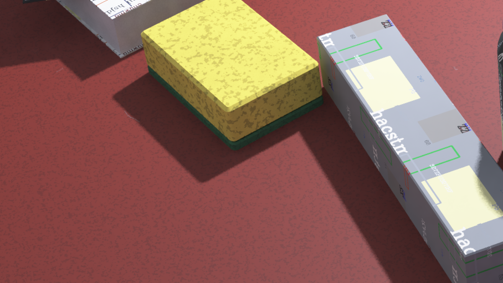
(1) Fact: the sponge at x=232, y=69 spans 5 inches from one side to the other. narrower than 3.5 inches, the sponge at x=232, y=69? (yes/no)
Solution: no
